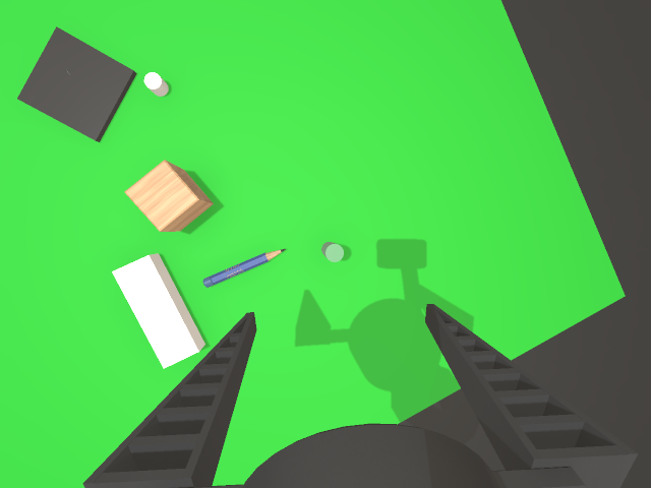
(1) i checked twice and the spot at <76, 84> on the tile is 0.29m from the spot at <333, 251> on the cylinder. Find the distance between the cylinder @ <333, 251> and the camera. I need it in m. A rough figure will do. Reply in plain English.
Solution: That's 0.26m.
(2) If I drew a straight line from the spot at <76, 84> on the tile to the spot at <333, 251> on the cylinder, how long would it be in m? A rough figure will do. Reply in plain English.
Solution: 0.29m
